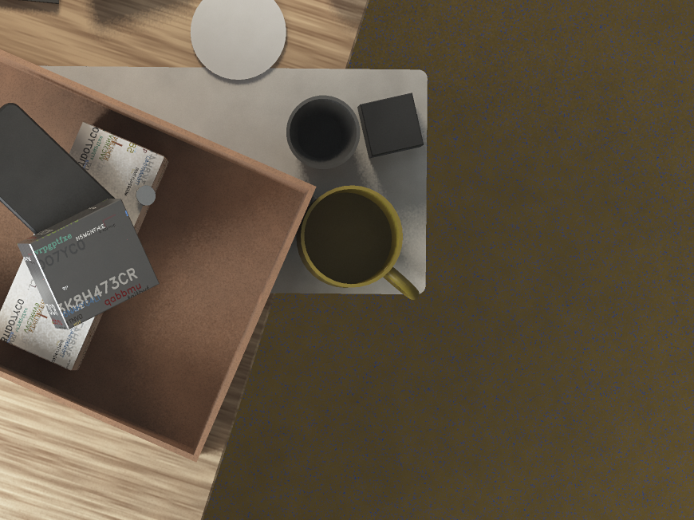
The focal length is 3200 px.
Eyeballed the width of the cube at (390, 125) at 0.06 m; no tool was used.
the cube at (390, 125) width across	0.05 m
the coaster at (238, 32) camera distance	2.89 m
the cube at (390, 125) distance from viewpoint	2.84 m
